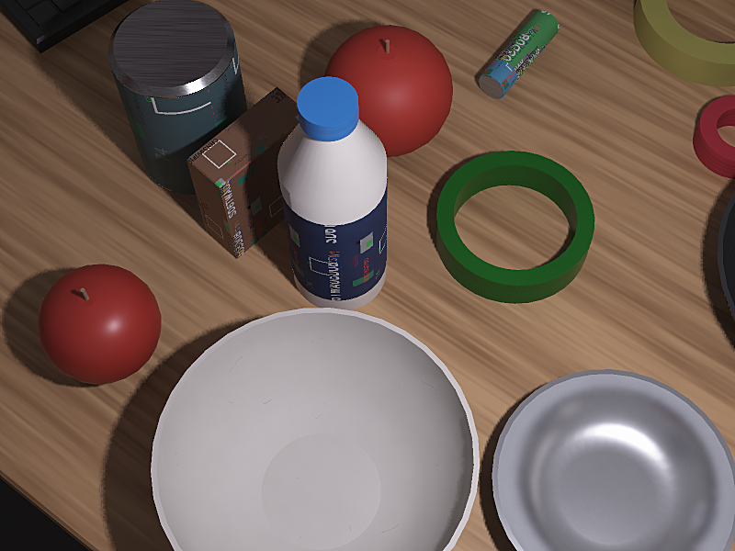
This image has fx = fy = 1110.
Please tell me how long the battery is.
About 73 millimetres
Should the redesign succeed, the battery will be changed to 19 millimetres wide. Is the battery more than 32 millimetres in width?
No
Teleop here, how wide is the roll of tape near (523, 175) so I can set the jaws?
About 96 millimetres
